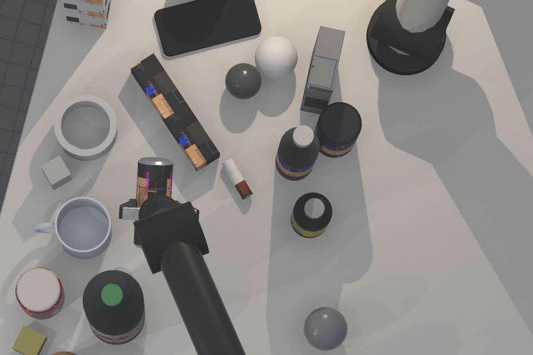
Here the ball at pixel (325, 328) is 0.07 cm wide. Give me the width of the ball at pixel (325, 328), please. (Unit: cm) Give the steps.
0.07 cm can't be right, so I'll go by the picture.
Depth ≈ 340.2 cm
Opposite edges: (310, 313), (340, 343)
Apparent span = √((340 - 310)² + (343 - 313)²) = 42 px
Focal length ≈ 2250 px
Real span = depth × apparent span / focal length = 340.2 × 42 / 2250 = 6.4 cm
